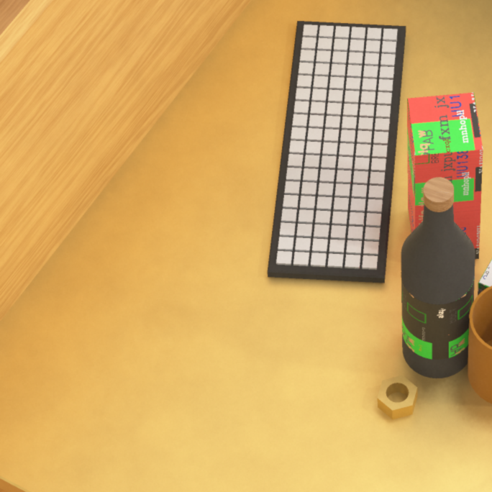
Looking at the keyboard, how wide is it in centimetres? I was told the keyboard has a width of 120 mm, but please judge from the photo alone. 13
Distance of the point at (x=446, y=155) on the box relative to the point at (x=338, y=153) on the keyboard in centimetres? 26
